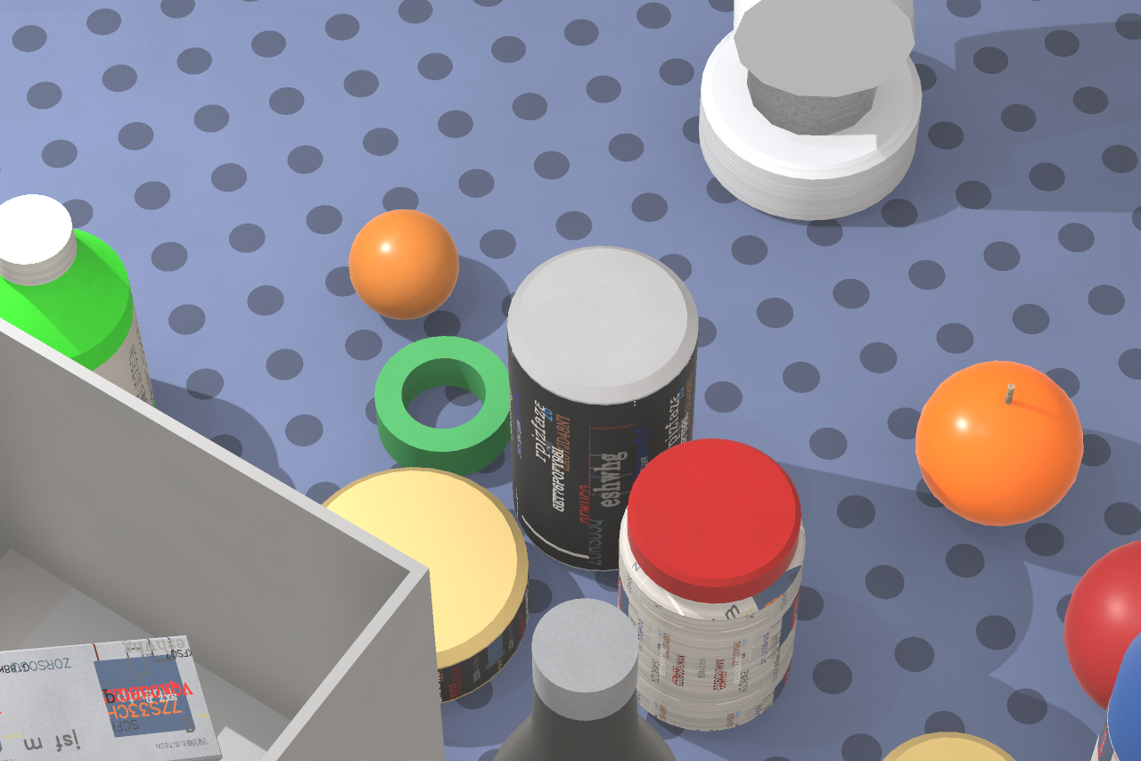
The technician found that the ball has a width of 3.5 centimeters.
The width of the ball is 3.5 centimeters.
